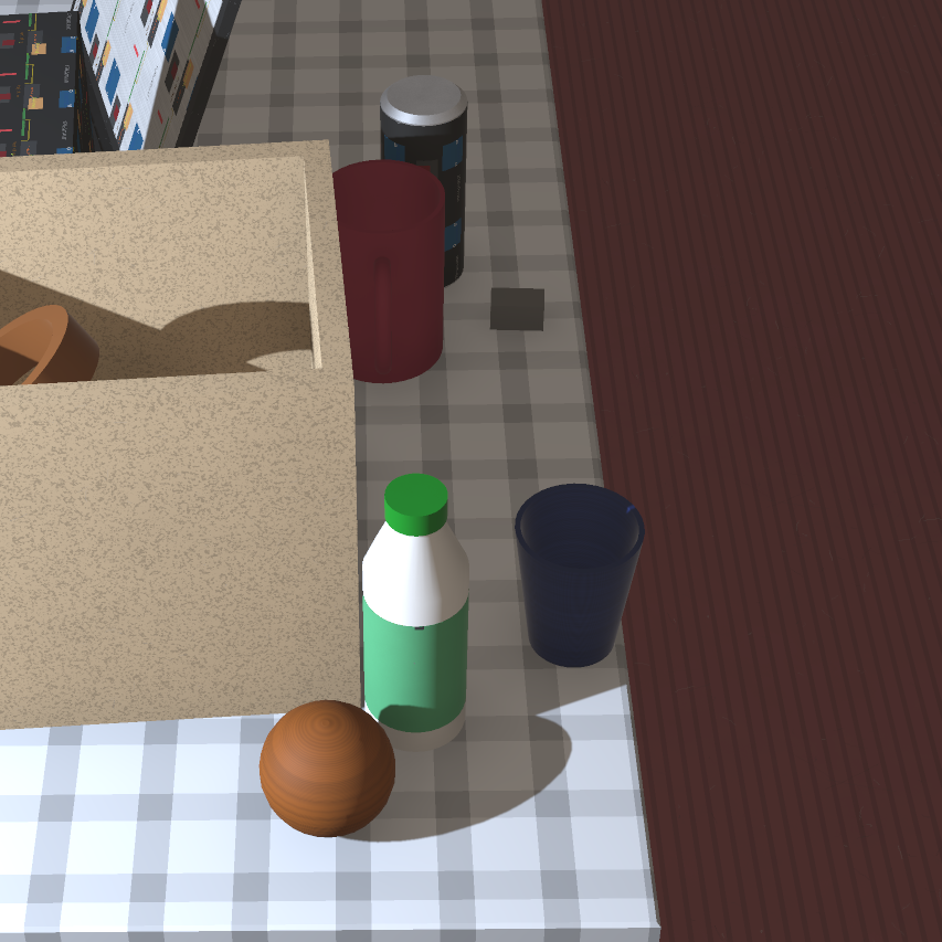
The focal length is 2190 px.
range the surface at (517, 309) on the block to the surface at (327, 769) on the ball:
17 inches
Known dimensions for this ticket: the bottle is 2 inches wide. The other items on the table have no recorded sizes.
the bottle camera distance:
42 inches
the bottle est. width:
2 inches
